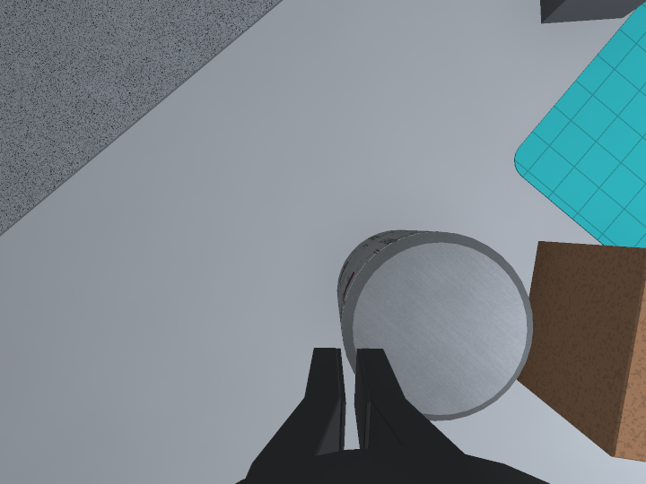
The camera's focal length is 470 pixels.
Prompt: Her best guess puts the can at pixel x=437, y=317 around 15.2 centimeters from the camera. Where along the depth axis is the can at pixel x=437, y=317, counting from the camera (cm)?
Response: 17.7 centimeters.

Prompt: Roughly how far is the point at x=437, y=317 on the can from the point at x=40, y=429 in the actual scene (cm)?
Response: 26.4 centimeters.

